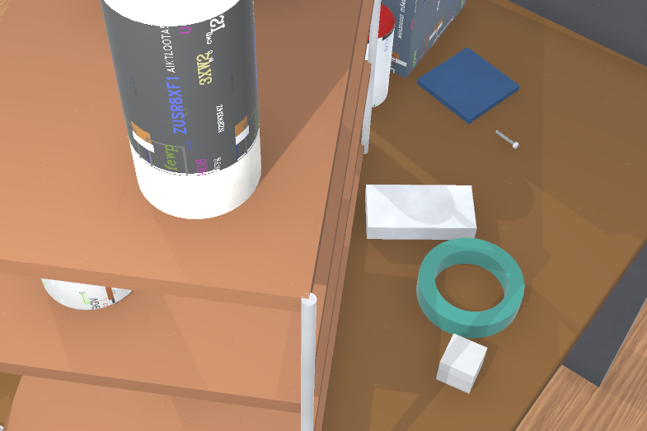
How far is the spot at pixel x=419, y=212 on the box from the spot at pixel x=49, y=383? ~17.7 in
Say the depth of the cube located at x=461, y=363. ~37.2 in
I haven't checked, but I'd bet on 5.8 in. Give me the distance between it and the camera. ~37.2 in
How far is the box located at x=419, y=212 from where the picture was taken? ~42.1 in
